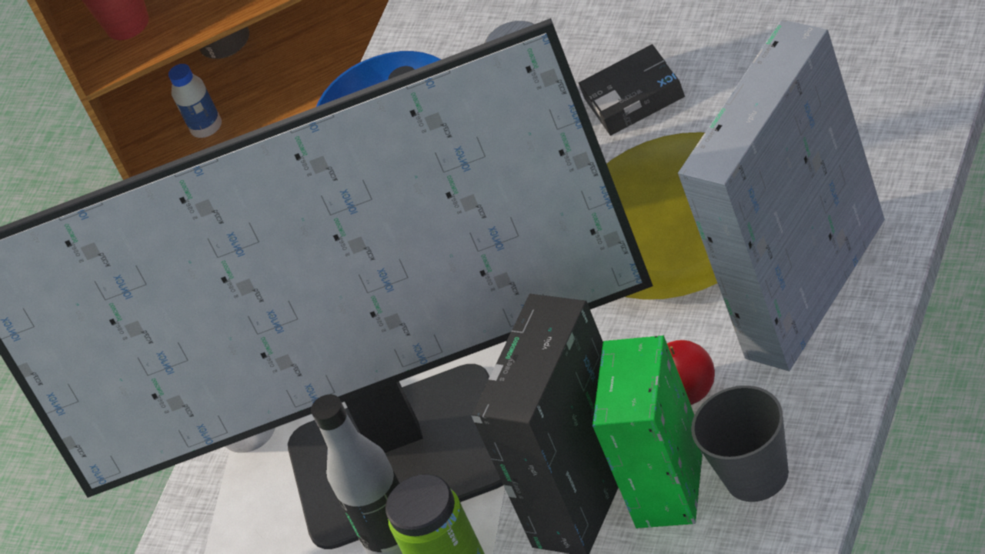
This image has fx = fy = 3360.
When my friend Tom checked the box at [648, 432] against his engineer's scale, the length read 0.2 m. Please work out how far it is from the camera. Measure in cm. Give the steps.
Actual size = 20.0 cm, as given
Edge pixels: (627, 338), (664, 525)
Size in pixels = √((664 − 627)² + (525 − 338)²) = 191 px
Depth = focal length × actual size ÷ size in pixels = 3360 × 20.0 ÷ 191 = 351.8 cm
